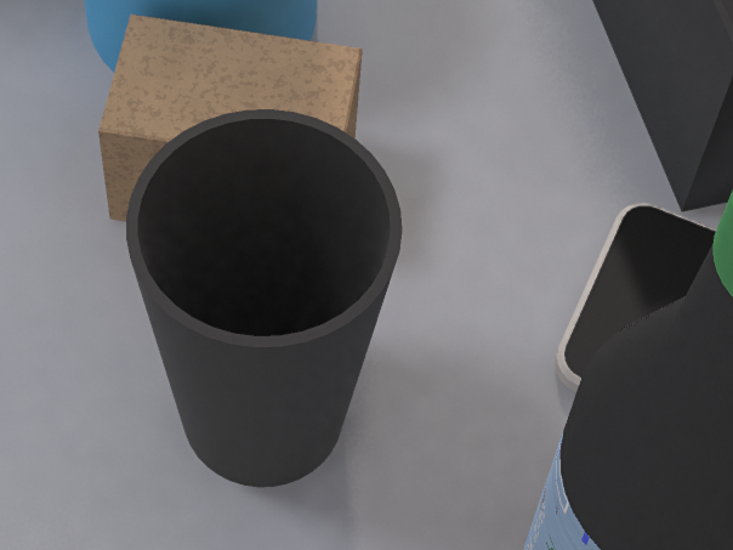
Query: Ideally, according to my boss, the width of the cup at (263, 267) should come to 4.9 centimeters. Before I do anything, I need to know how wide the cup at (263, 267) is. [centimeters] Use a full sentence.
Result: The width across the cup at (263, 267) works out to 6.7 centimeters.
